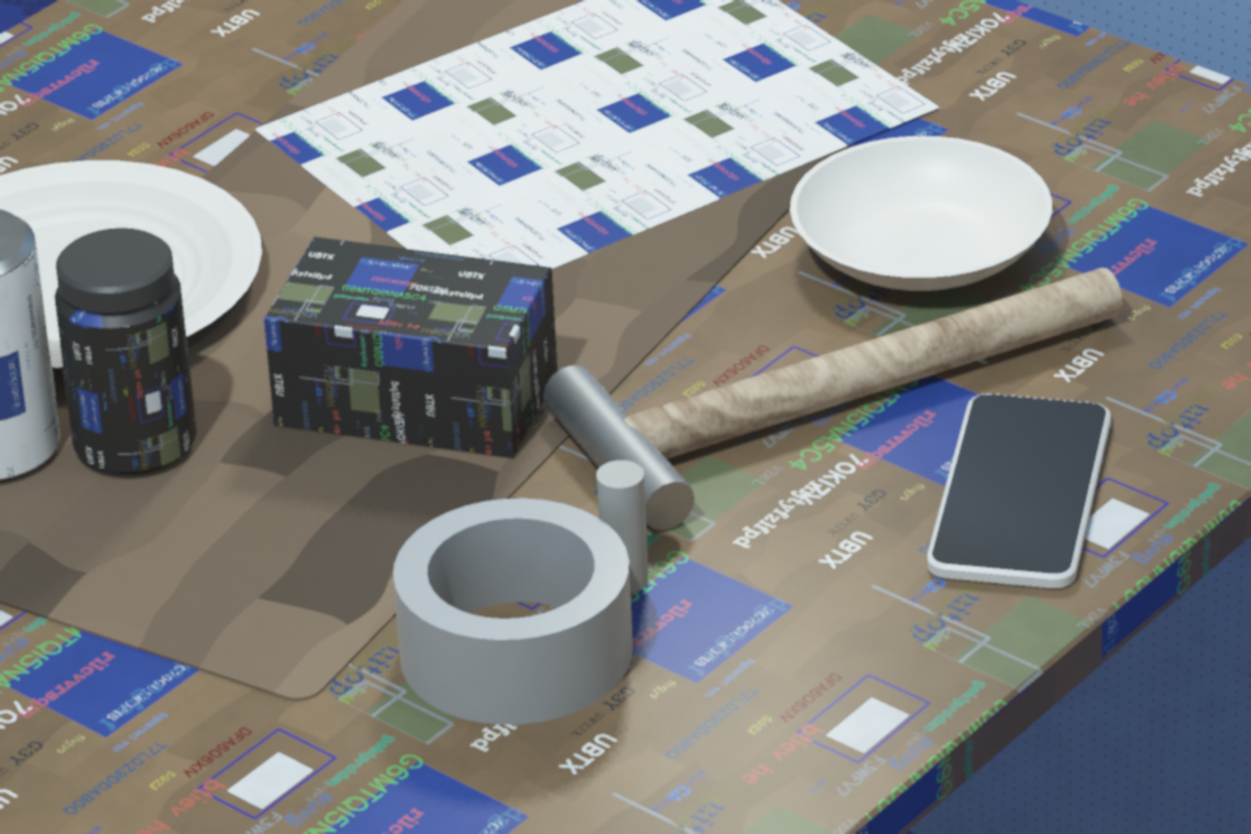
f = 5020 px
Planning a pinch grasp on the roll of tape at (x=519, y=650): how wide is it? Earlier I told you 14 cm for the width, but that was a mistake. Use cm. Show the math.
Depth ≈ 225.4 cm
Edges: (396, 617), (629, 606)
Size in pixels = √((629 - 396)² + (617 - 606)²) = 233 px
True size = depth × size in pixels / focal length = 225.4 × 233 / 5020 = 10.5 cm
